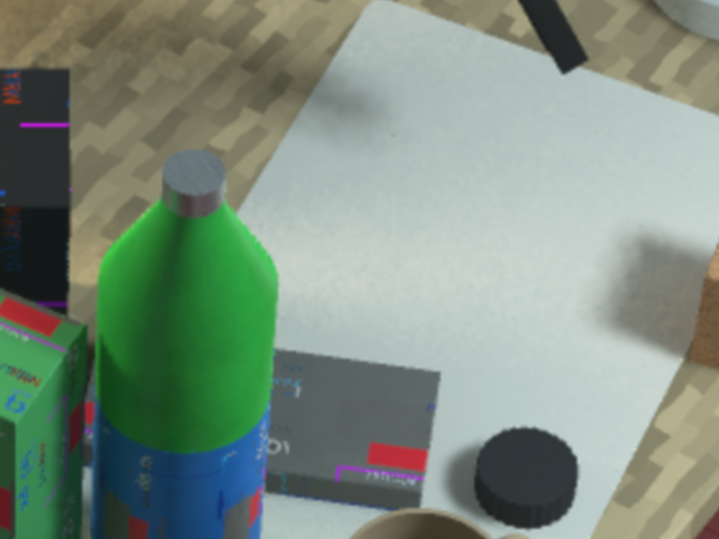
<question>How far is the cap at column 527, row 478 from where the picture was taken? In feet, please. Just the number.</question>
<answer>8.1</answer>
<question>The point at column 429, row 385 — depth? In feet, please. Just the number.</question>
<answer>8.2</answer>
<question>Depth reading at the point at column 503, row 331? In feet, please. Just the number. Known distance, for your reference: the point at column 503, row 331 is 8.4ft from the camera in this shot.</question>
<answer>8.4</answer>
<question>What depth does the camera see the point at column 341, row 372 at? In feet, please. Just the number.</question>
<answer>8.2</answer>
